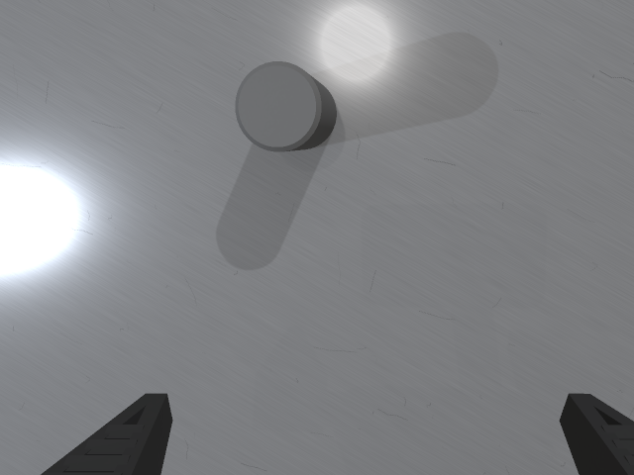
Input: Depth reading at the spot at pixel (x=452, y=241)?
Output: Around 202 mm
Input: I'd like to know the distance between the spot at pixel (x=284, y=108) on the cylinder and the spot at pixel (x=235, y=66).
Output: Around 56 mm
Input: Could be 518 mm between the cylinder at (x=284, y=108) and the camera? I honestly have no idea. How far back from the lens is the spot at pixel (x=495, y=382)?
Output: Around 209 mm
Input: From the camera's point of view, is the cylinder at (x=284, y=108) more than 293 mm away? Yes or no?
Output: No
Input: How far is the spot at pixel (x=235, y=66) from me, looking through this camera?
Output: Around 202 mm
